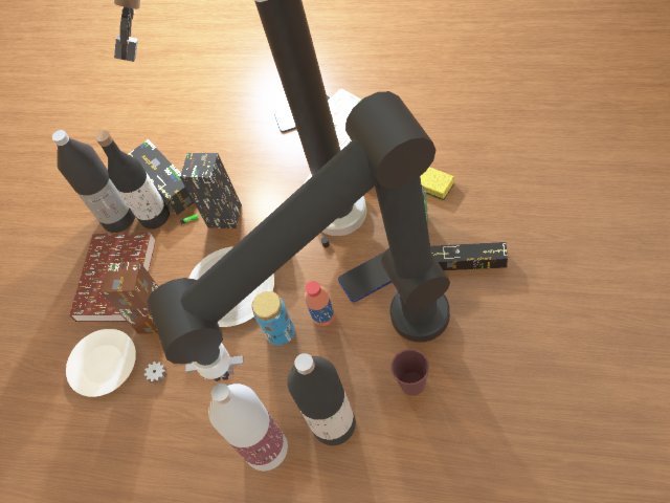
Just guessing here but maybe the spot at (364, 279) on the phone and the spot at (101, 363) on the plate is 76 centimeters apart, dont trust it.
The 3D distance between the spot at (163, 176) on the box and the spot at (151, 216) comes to 11 centimeters.
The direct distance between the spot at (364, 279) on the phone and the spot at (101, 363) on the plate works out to 61 centimeters.
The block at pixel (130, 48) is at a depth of 152 centimeters.
